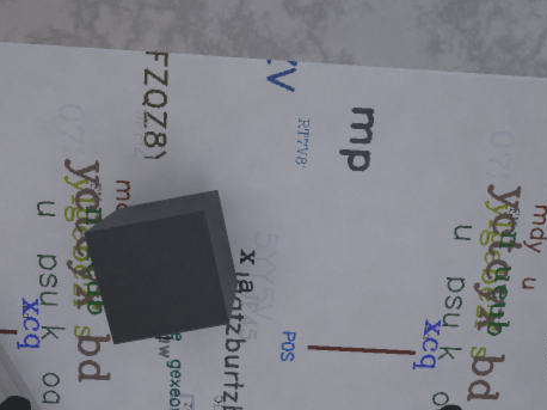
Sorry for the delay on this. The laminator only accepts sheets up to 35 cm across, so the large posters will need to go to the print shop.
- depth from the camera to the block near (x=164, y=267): 22 cm
